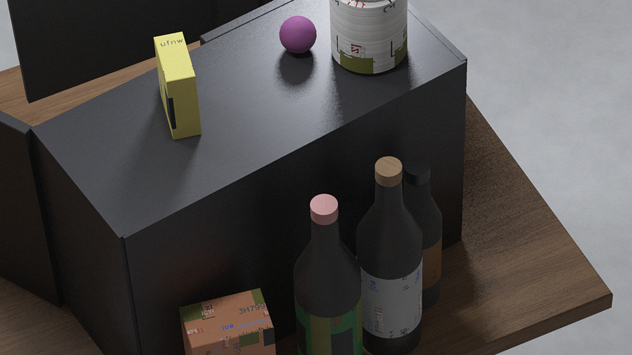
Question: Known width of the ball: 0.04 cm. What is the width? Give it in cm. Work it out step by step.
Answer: 0.04 cm can't be right, so I'll go by the picture.
Distance ≈ 233.2 cm
Edges: (279, 34), (316, 34)
Span in pixels = 316 - 279 = 37 px
Focal length ≈ 2060 px
Real span = distance × span in pixels / focal length = 233.2 × 37 / 2060 = 4.2 cm
